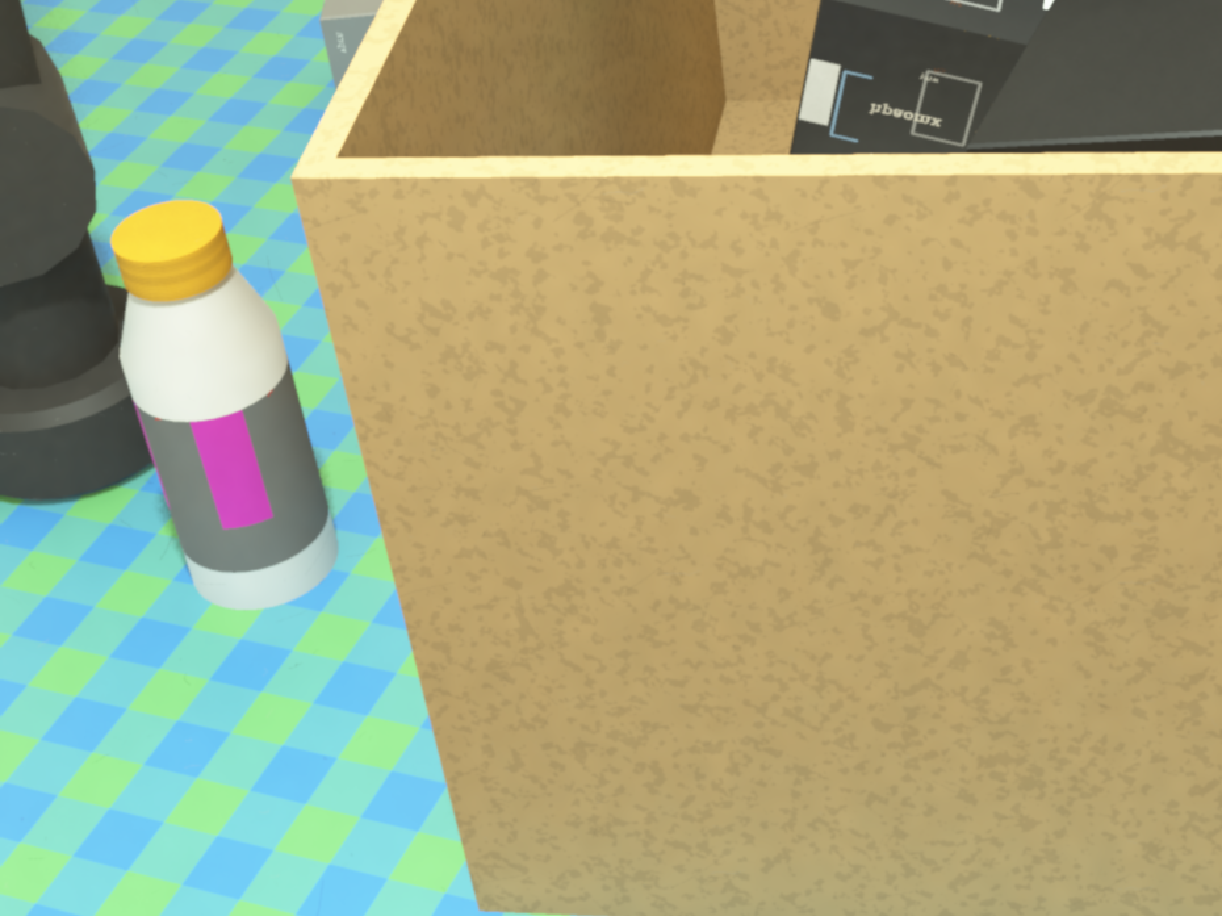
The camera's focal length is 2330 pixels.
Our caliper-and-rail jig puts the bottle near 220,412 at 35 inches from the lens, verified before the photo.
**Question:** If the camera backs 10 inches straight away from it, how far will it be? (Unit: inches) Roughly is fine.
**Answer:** It works out to 45 inches.

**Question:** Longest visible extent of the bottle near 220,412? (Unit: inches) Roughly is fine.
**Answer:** It's 7 inches long.

